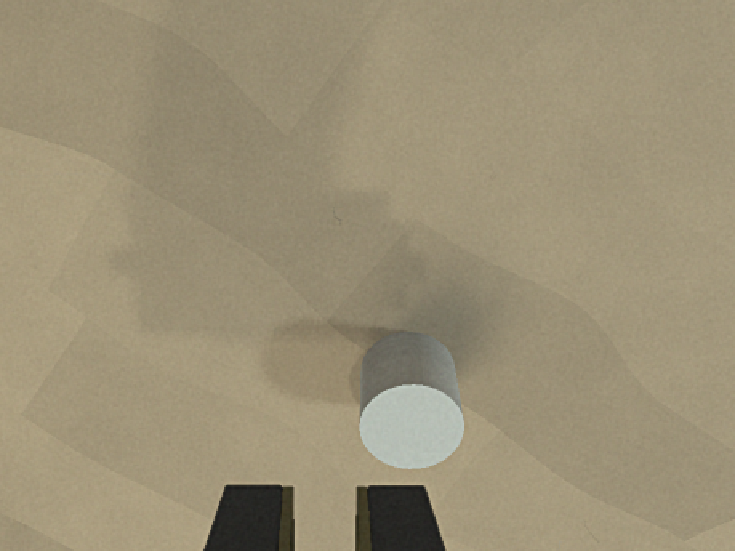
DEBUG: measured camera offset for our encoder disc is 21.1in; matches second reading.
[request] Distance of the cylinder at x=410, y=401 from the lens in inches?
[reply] The camera is 9.6in from the cylinder at x=410, y=401.
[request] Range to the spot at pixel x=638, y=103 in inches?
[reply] The camera is 9.2in from the spot at pixel x=638, y=103.
